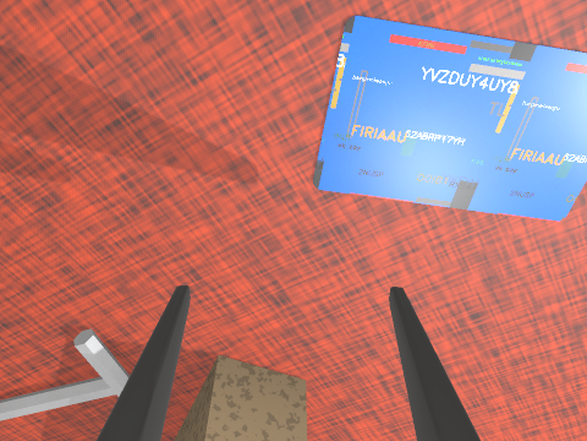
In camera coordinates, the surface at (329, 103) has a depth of 0.145 metres.
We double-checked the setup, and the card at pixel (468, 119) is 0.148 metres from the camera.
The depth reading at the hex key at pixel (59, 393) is 0.215 metres.
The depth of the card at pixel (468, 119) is 0.148 metres.
